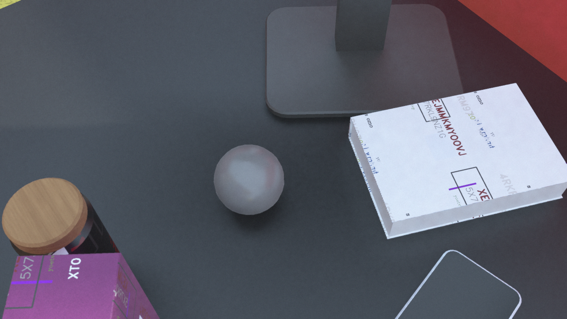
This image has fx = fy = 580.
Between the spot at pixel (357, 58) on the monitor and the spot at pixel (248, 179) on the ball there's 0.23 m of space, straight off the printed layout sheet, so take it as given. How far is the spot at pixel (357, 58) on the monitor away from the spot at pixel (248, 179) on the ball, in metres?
0.23 m
